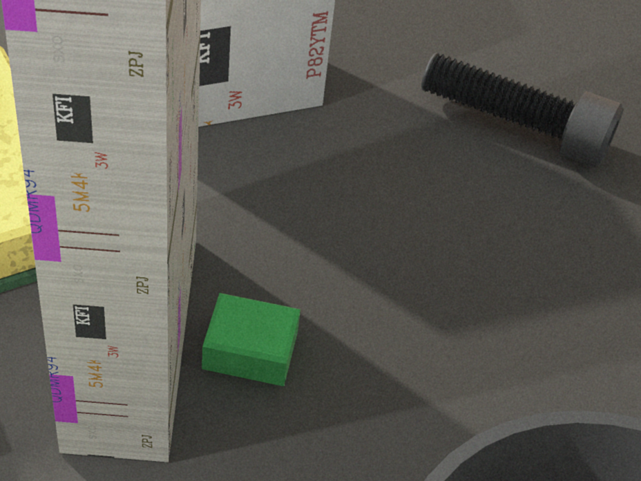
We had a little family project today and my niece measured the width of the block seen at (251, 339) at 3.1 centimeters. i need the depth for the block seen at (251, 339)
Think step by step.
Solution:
Physical span ≈ 3.1 cm (as stated)
Endpoints: (208, 330), (293, 348)
Span in the image = √((293 − 208)² + (348 − 330)²) = 87 px
Focal length ≈ 1230 px
Distance from the camera = focal length × physical span ÷ span in the image = 1230 × 3.1 ÷ 87 = 43.8 cm
